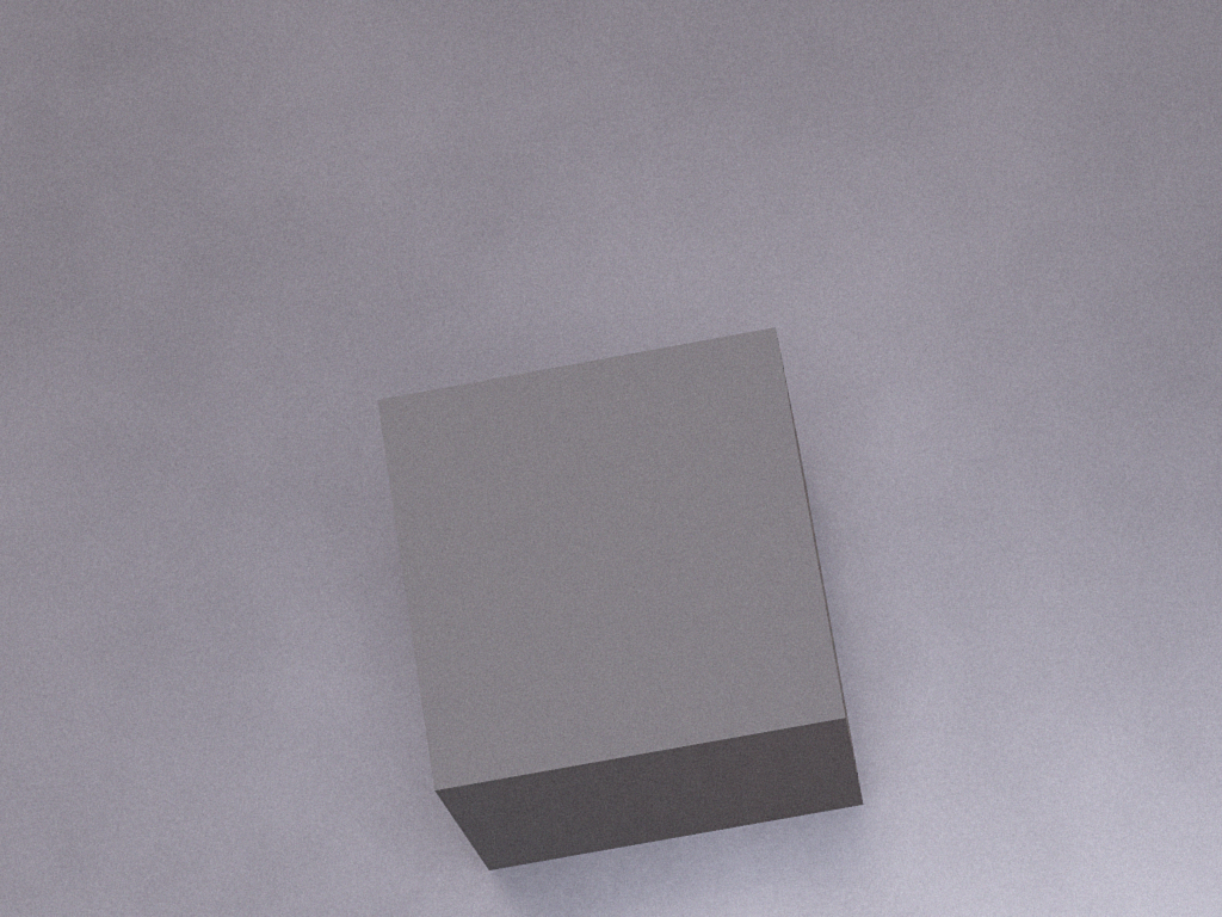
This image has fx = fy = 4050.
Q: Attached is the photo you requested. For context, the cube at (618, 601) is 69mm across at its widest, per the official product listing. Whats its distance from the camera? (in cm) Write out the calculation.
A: Real size = 6.9 cm (from the question)
Endpoints: (413, 638), (820, 565)
Apparent size = √((820 − 413)² + (638 − 565)²) = 413 px
Depth = focal length × real size / apparent size = 4050 × 6.9 / 413 = 67.7 cm
